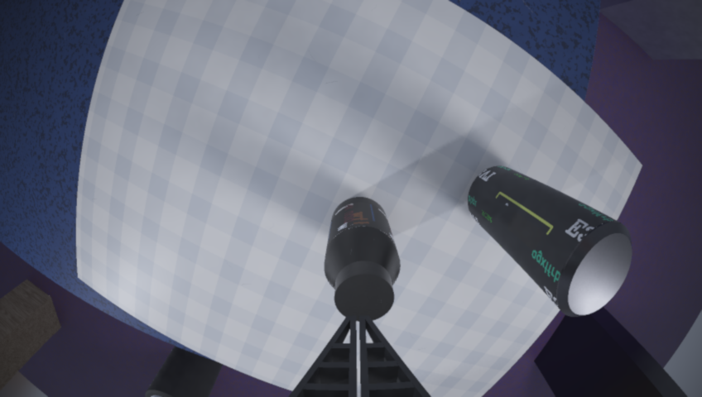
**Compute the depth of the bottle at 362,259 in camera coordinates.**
153 millimeters.

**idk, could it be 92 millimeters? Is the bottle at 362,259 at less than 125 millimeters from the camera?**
No.

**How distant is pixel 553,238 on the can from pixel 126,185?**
329 millimeters.

